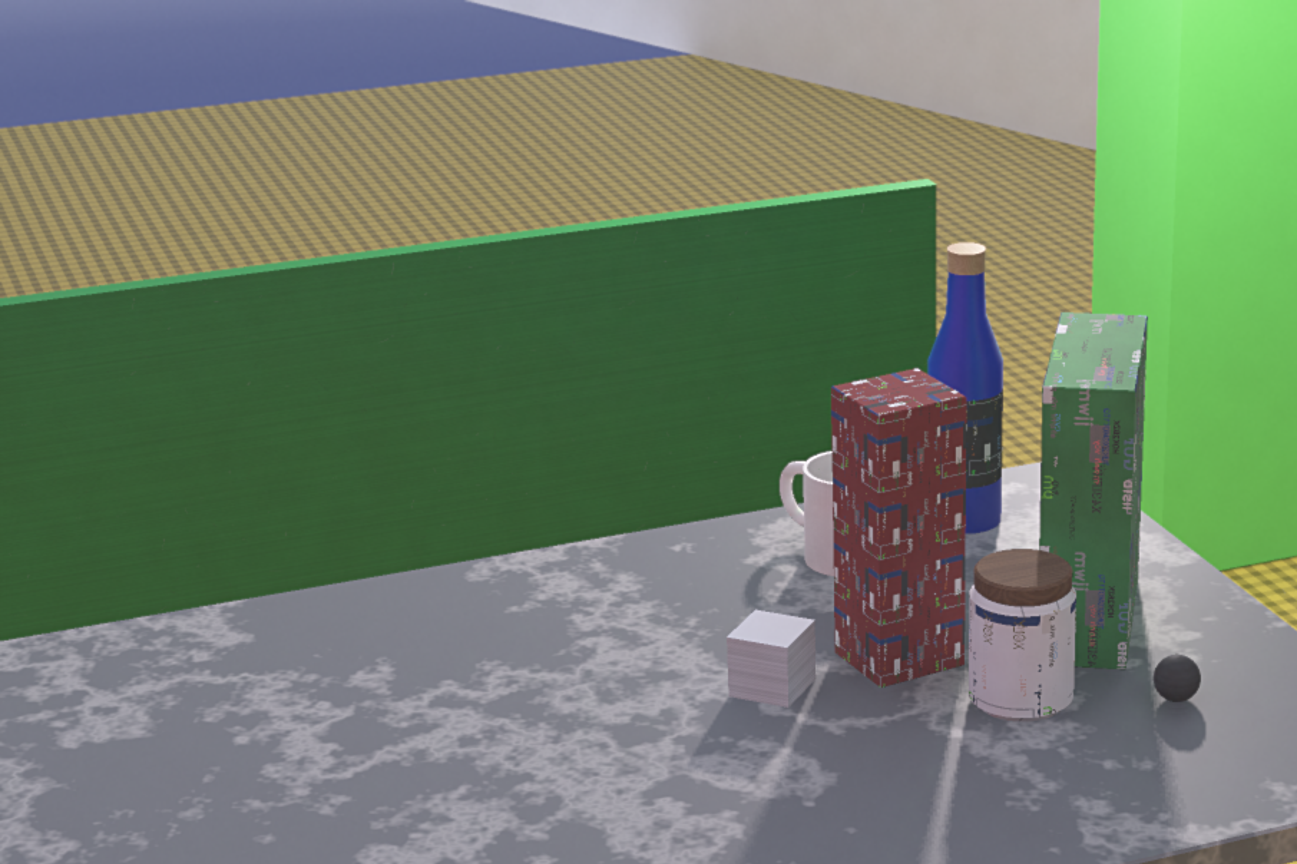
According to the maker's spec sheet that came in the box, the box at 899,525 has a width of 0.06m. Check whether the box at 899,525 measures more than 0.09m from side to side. No.
